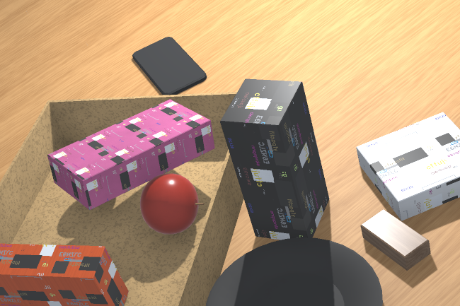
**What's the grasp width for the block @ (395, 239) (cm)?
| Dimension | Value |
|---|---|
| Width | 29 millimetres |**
2.9 cm

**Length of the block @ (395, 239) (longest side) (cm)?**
5.4 cm

